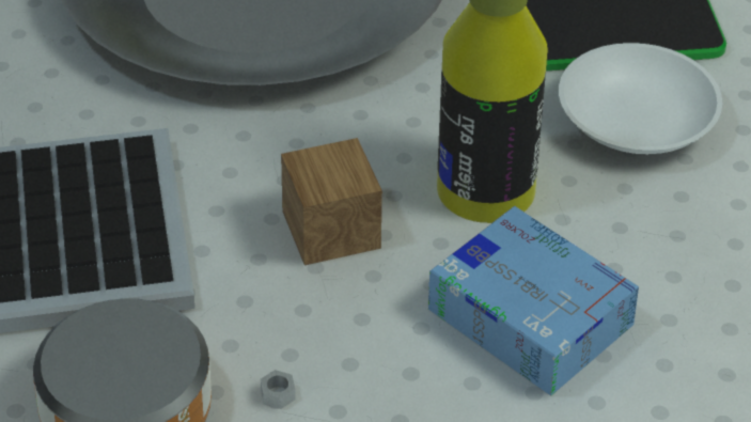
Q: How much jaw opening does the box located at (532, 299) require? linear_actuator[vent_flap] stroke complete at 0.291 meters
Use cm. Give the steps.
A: Distance ≈ 101.8 cm
Opposite edges: (461, 246), (605, 348)
Size in the image = √((605 - 461)² + (348 - 246)²) = 176 px
Focal length ≈ 2000 px
Actual size = distance × size in the image / focal length = 101.8 × 176 / 2000 = 9.0 cm
